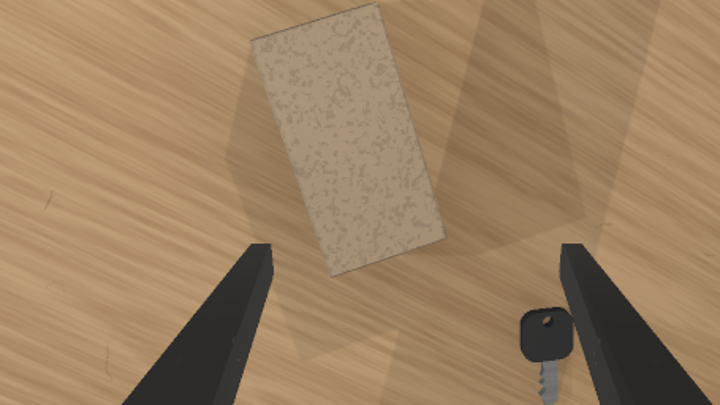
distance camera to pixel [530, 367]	266 mm
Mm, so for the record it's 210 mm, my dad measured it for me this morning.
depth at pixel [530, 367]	210 mm
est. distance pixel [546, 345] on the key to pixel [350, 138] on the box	85 mm
